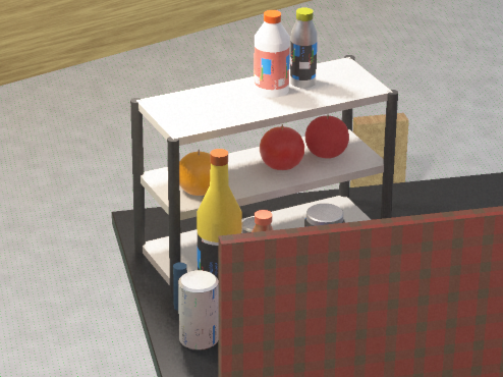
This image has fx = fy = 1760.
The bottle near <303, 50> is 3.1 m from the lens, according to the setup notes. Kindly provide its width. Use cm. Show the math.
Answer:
Distance = 310.0 cm, as given
Edge pixels: (290, 47), (316, 47)
Apparent span = 316 - 290 = 26 px
Actual span = distance × apparent span / focal length = 310.0 × 26 / 1760 = 4.6 cm
